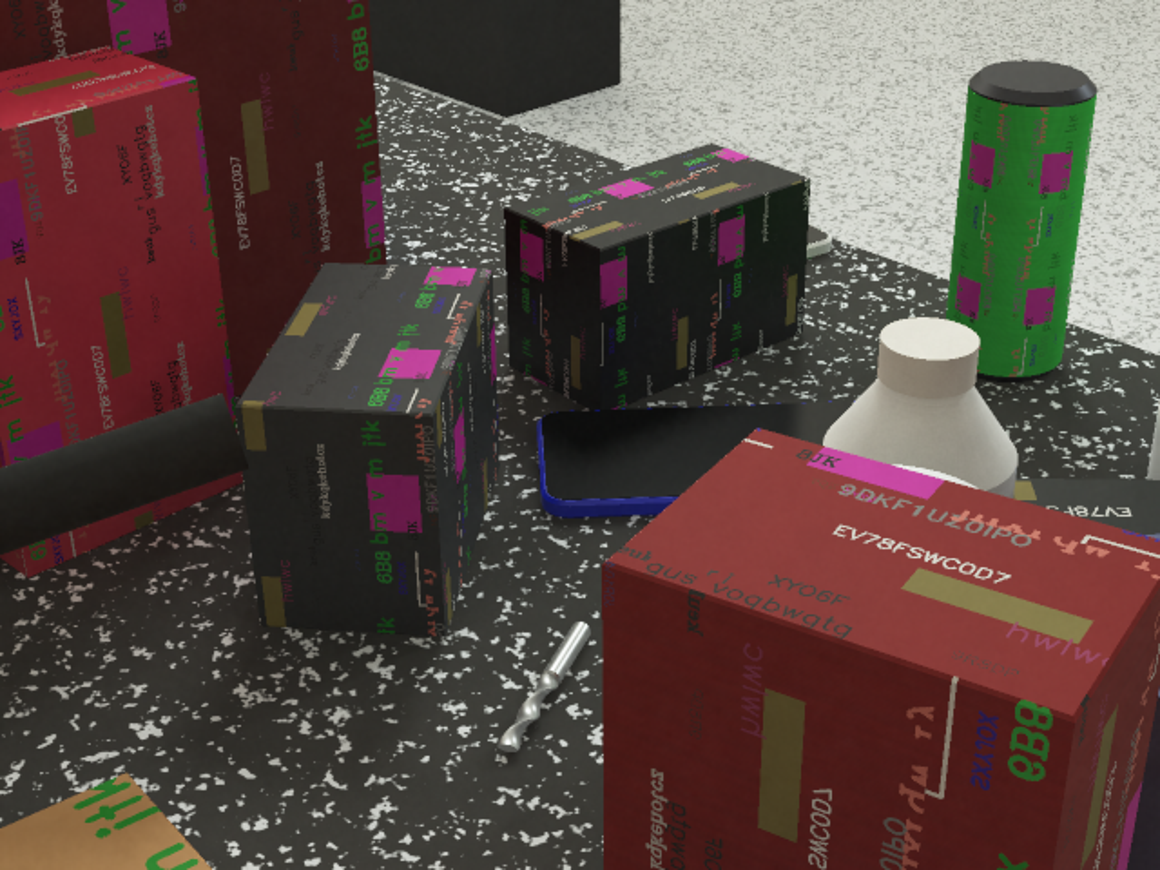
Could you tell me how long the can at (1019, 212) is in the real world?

Approx. 140 mm.

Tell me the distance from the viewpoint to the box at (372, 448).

Approx. 591 mm.

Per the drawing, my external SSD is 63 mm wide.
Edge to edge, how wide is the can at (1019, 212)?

Approx. 51 mm.

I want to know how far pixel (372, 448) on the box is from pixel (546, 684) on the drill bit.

Approx. 98 mm.

